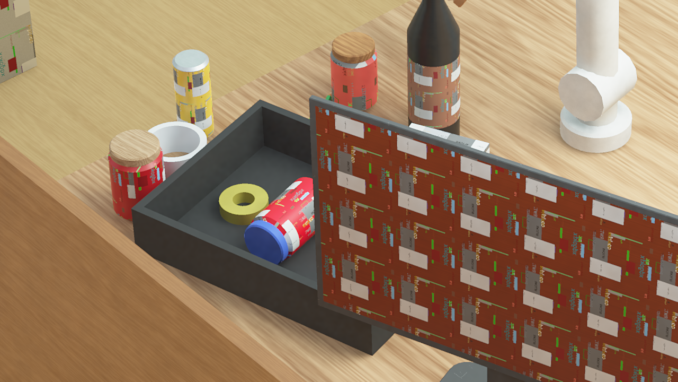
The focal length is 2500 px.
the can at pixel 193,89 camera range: 3.62 m.
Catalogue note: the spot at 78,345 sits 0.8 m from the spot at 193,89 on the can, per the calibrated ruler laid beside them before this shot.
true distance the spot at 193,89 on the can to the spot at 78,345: 0.8 m.
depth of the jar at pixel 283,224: 3.4 m.
